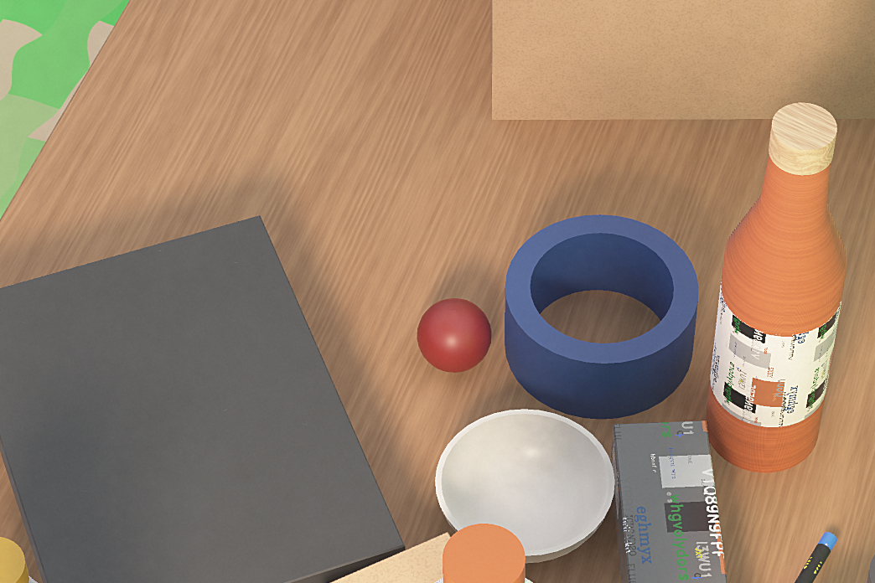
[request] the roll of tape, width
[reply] approx. 0.1 metres
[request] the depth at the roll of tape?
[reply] approx. 1.39 metres
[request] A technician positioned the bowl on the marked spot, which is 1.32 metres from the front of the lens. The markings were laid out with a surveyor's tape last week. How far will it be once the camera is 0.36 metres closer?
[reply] 0.96 metres
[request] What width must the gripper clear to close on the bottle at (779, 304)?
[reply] approx. 0.06 metres
